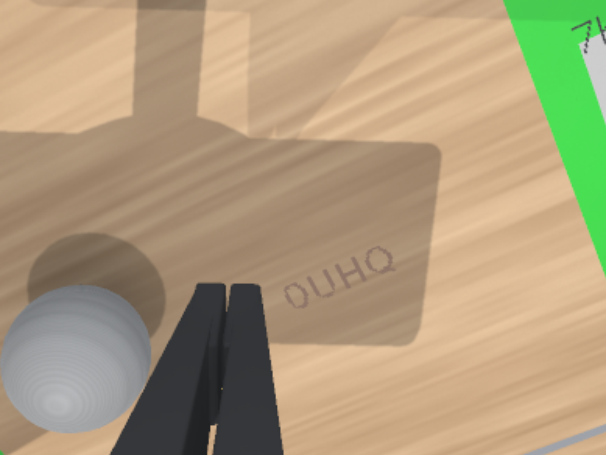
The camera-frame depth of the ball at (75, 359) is 18.9 centimeters.
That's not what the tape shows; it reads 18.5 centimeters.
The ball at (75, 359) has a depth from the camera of 18.5 centimeters.
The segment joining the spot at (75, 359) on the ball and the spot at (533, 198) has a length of 13.8 centimeters.
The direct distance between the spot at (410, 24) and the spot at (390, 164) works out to 4 centimeters.
